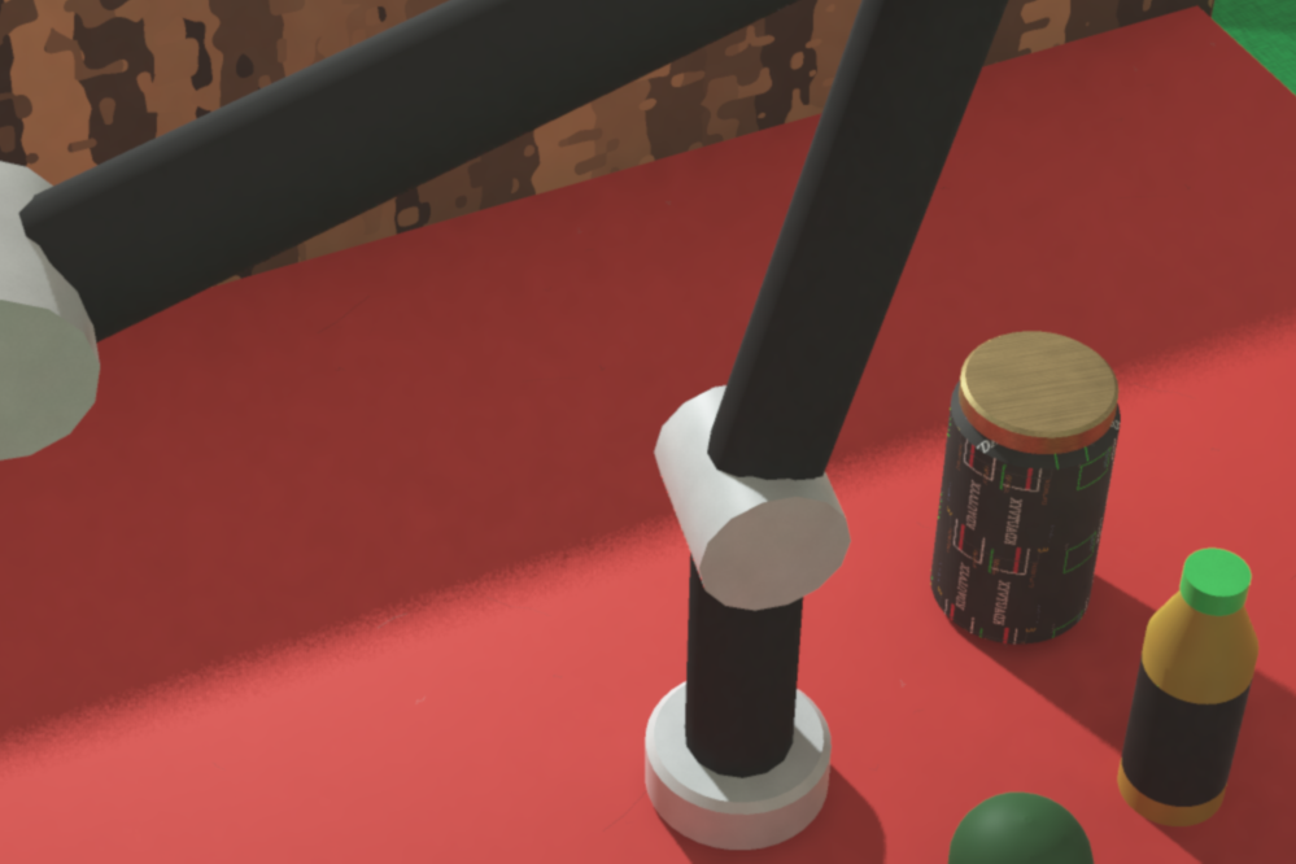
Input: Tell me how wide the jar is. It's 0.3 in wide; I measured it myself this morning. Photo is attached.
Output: Roughly 0.3ft. The 0.3 in figure must have the wrong number or unit.
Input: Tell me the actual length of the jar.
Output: 0.5ft
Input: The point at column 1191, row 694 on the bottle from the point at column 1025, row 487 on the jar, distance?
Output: 0.4ft
